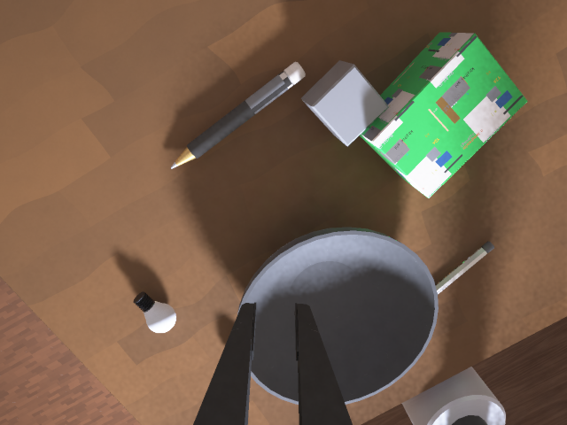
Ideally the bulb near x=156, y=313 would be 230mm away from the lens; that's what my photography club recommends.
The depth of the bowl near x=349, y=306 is 415mm.
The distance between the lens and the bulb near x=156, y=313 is 370mm.
